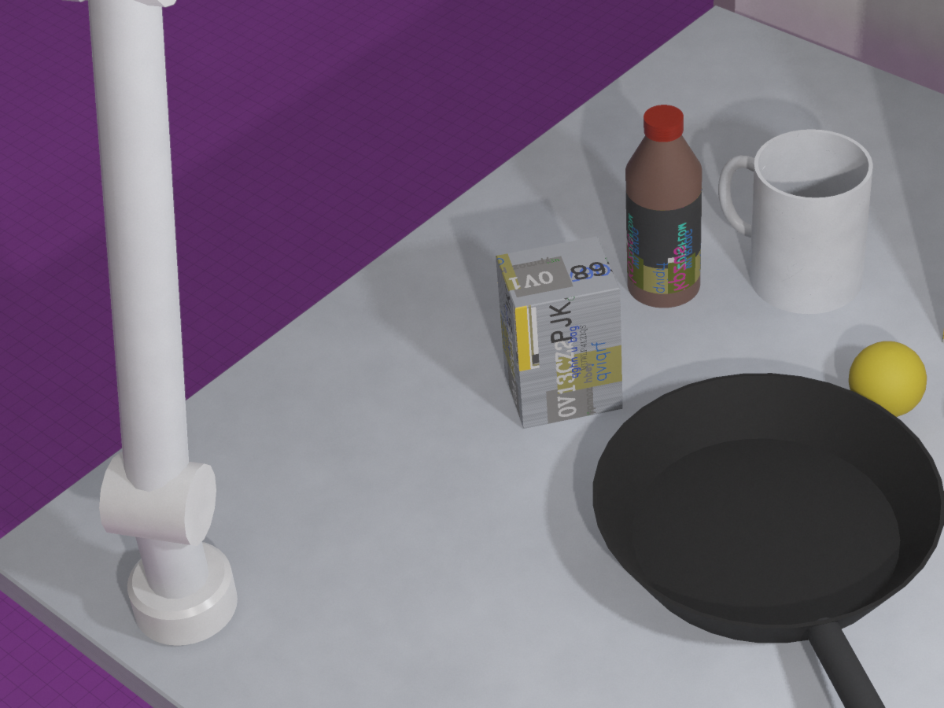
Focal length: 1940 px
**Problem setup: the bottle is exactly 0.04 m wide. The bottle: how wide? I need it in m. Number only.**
0.04

